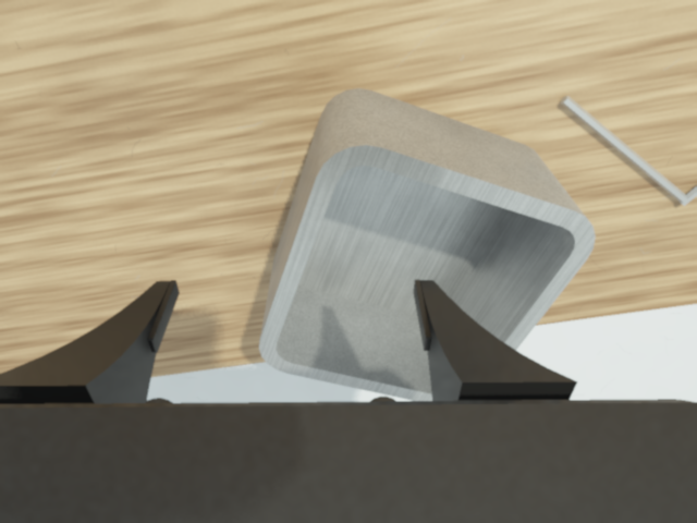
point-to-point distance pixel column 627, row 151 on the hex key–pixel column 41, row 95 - 213 mm.
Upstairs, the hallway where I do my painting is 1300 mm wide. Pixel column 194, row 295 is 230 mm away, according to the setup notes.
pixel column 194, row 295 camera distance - 230 mm.
